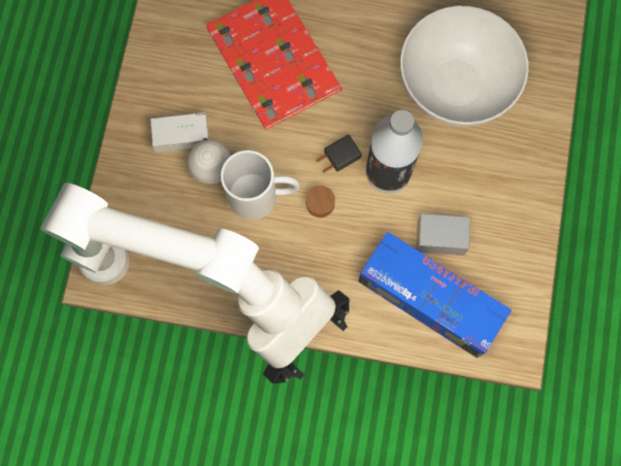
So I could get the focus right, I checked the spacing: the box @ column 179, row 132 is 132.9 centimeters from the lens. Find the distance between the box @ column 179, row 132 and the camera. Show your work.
Depth = 132.9 cm, as given
There's nothing to calculate: the depth is 132.9 cm.
